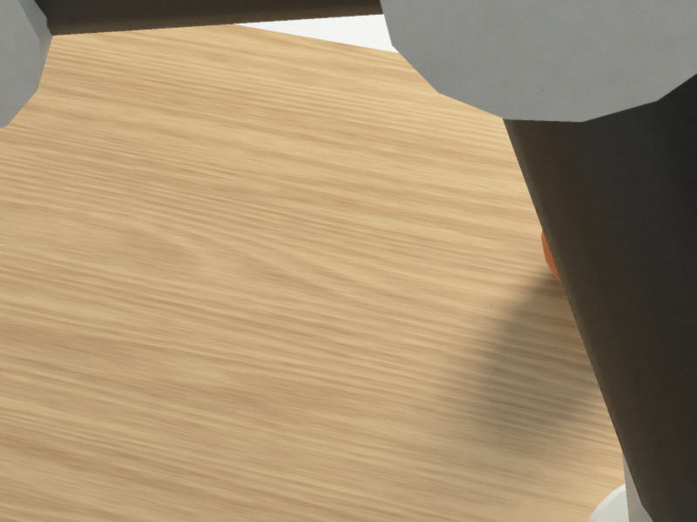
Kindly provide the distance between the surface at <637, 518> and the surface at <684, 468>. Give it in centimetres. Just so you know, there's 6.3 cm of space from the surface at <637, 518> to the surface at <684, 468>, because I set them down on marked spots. Between the surface at <637, 518> and the surface at <684, 468>, the distance is 6.3 cm.
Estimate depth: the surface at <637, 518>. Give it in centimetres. The depth of the surface at <637, 518> is 39.4 cm.
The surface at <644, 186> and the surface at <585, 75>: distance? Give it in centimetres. Going straight from the surface at <644, 186> to the surface at <585, 75> covers 4.4 cm.
